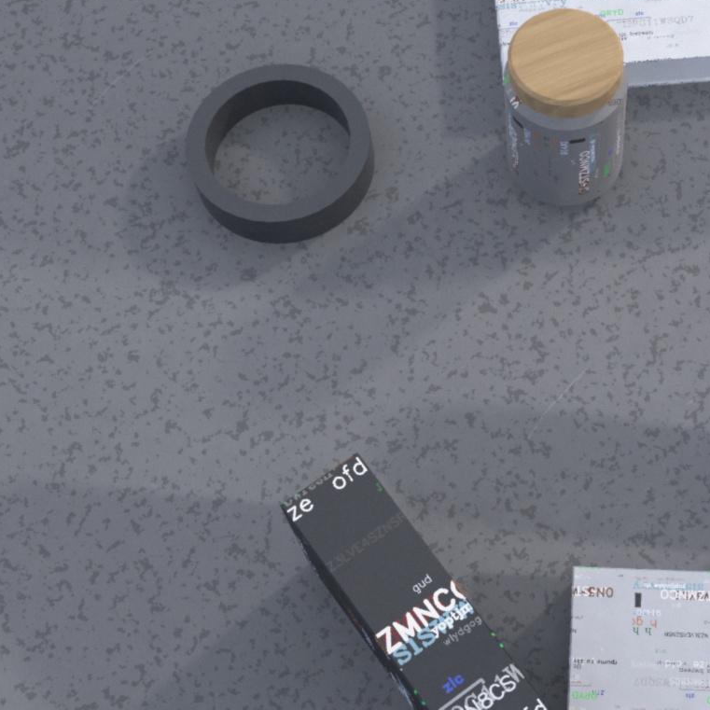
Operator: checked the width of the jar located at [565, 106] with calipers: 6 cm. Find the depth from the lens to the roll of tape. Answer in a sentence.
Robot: The roll of tape sits 88.3 cm from the camera.
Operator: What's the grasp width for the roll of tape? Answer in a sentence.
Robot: Edge to edge, the roll of tape spans 9.6 cm.
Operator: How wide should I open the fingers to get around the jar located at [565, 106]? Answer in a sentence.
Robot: The width across the jar located at [565, 106] works out to 6 cm.
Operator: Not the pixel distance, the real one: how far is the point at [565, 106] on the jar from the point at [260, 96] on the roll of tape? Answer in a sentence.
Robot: The Euclidean distance from the point at [565, 106] on the jar to the point at [260, 96] on the roll of tape measures 19.9 cm.
